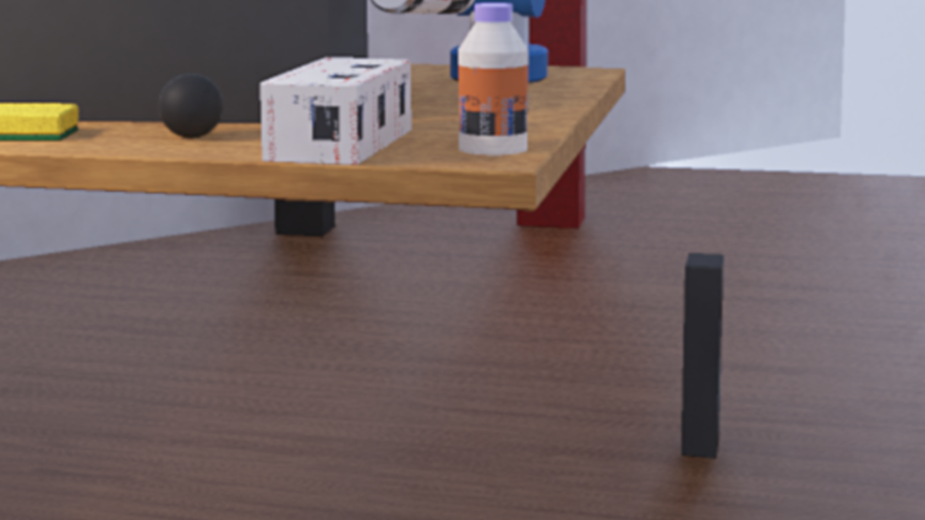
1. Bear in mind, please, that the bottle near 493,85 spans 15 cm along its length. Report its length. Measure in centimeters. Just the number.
15
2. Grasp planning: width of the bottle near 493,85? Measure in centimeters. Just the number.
7
